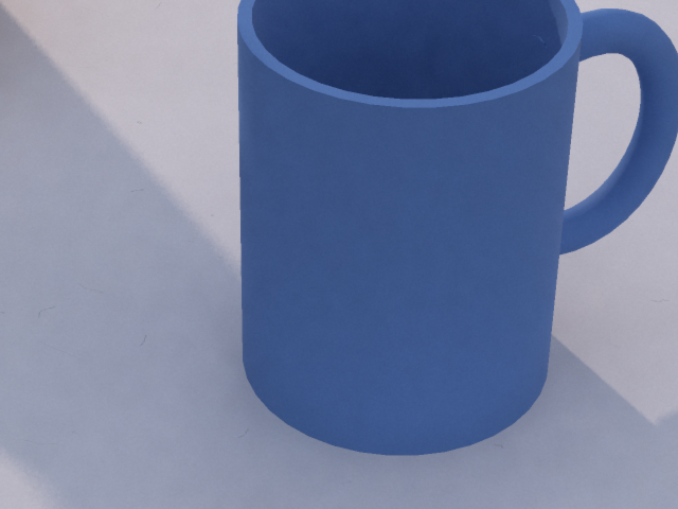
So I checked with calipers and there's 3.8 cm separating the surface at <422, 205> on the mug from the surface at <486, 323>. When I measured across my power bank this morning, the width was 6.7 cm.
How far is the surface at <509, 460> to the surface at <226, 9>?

About 21.6 cm

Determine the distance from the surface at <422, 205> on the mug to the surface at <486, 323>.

3.8 cm

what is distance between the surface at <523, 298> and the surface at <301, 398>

About 5.5 cm

